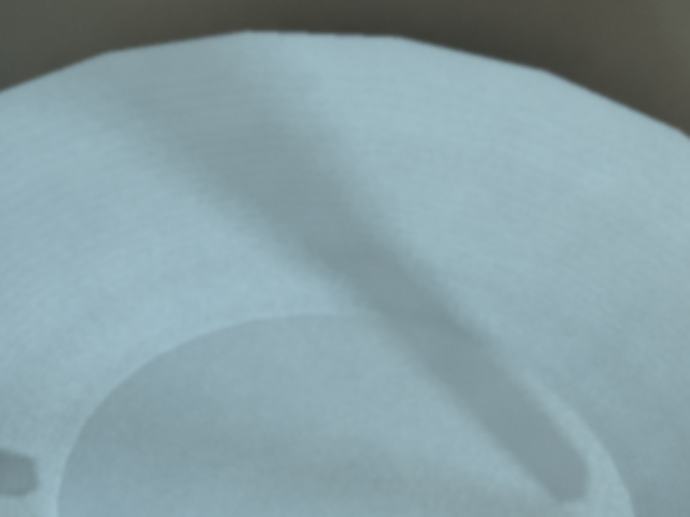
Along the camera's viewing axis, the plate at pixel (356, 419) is 105 mm out.
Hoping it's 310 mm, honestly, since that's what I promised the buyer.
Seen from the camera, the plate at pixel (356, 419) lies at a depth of 105 mm.
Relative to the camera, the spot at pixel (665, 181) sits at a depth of 74 mm.
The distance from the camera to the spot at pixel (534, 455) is 103 mm.
